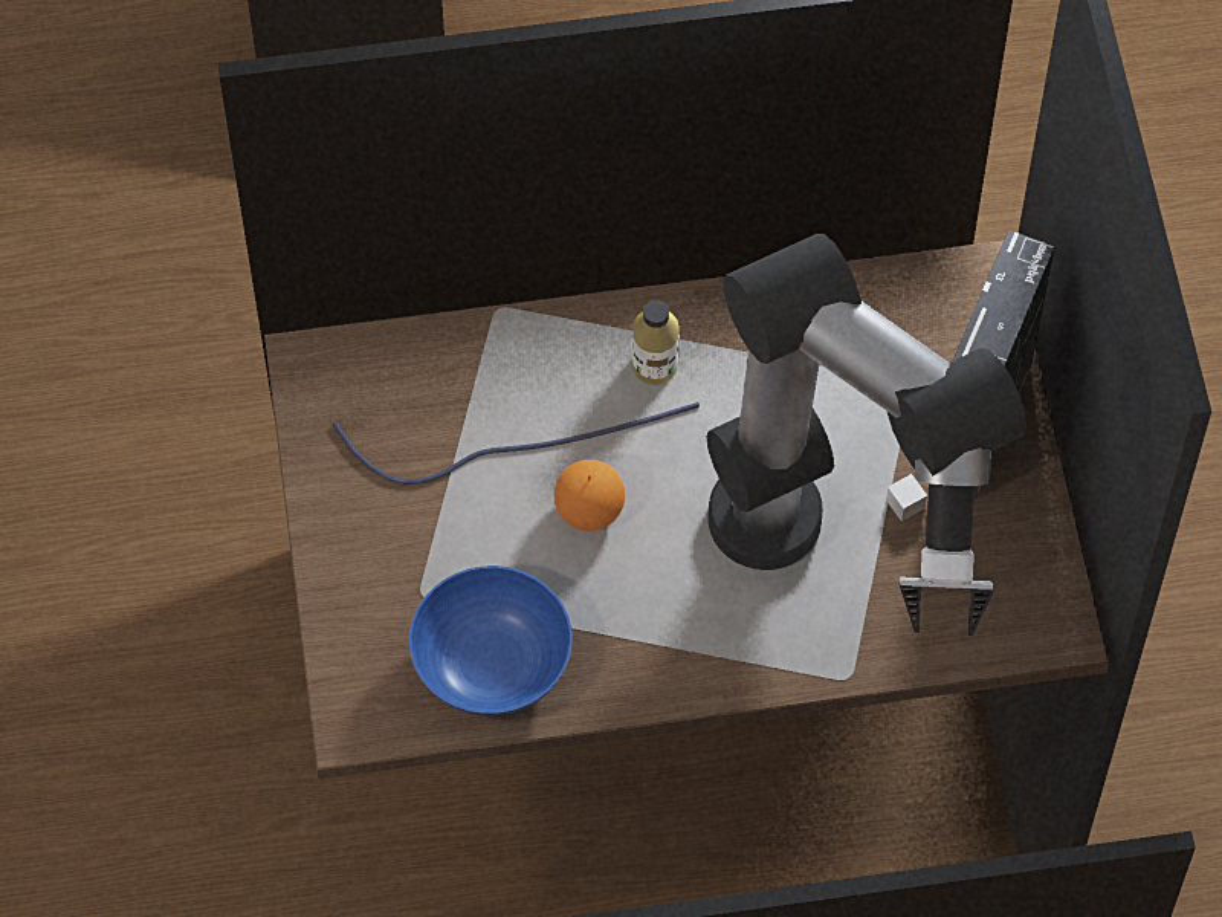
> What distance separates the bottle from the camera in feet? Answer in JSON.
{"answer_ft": 14.4}
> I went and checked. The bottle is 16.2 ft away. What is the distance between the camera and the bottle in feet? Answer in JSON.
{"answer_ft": 16.2}
